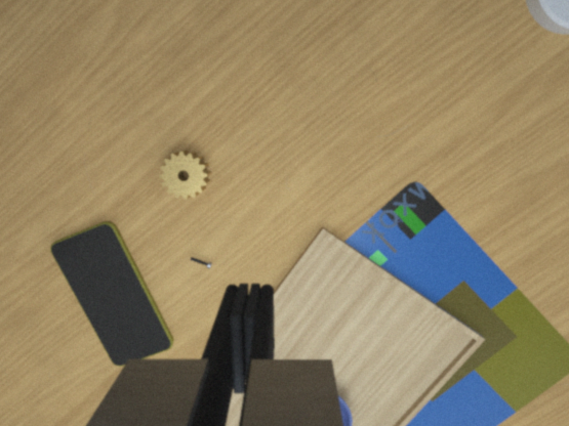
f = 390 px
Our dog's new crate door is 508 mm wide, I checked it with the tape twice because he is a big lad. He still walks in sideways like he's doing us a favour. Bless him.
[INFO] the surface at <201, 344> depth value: 443 mm
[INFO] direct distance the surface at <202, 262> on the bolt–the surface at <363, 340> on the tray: 200 mm
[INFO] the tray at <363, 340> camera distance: 435 mm
